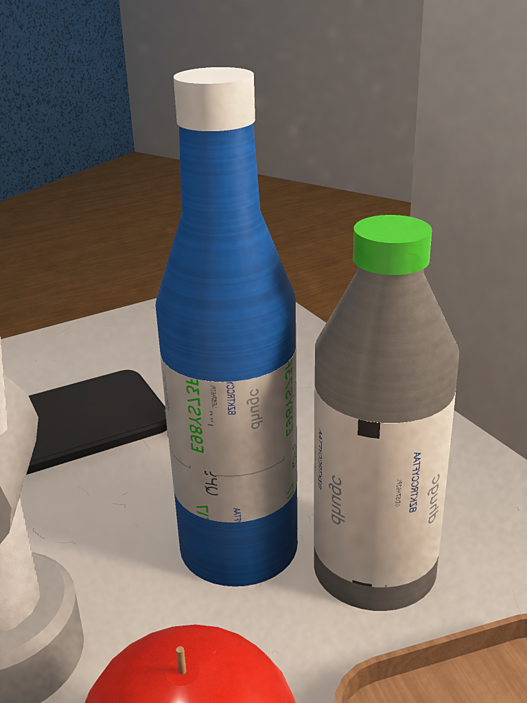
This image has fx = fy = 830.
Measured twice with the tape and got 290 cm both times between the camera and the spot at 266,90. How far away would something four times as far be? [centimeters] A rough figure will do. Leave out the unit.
1160
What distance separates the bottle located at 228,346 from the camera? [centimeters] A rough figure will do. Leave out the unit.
28
